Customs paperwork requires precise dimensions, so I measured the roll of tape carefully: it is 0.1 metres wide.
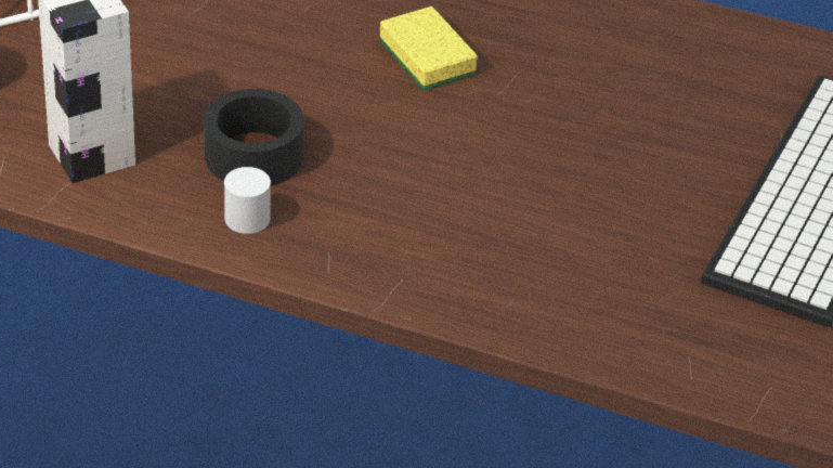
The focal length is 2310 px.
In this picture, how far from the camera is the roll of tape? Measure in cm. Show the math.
Real span: about 10.0 cm (from the question)
Endpoints: (205, 137), (303, 137)
Apparent span = 303 - 205 = 98 px
Depth = focal length * real span / apparent span = 2310 * 10.0 / 98 = 235.7 cm
